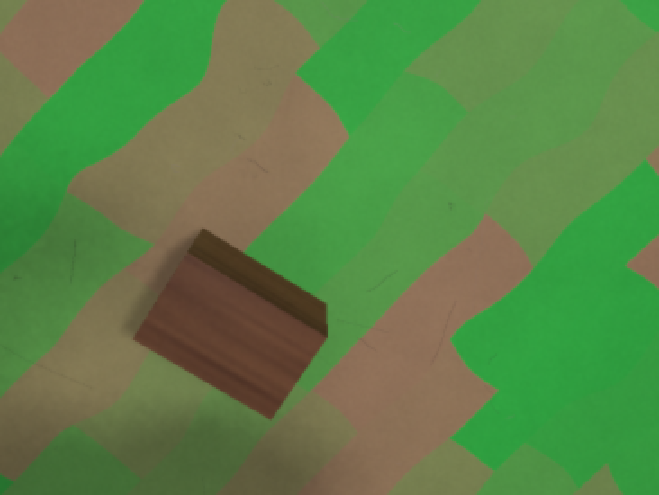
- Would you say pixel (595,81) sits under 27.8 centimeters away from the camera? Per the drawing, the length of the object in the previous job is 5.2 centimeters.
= yes
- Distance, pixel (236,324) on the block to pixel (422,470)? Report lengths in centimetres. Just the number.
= 8.5
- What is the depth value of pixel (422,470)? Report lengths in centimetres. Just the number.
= 26.2
